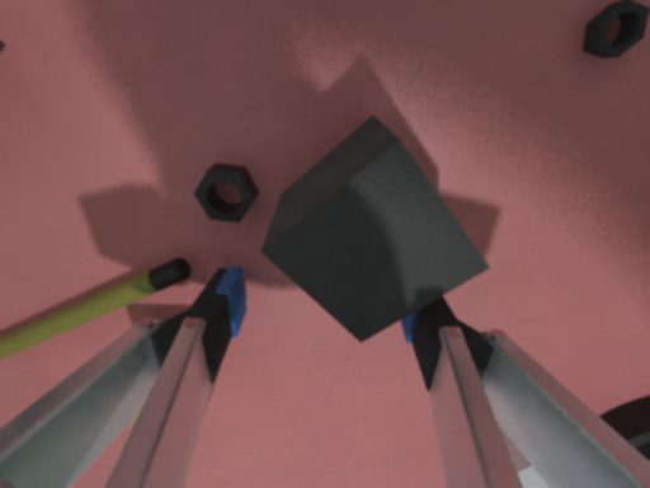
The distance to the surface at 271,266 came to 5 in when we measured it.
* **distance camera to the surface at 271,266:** 5 in.
